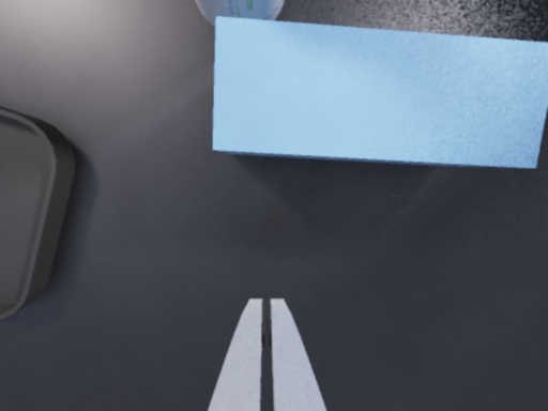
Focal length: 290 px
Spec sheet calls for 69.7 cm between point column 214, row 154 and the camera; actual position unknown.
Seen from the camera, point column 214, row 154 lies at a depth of 19.8 cm.
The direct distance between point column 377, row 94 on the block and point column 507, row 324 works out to 21.9 cm.
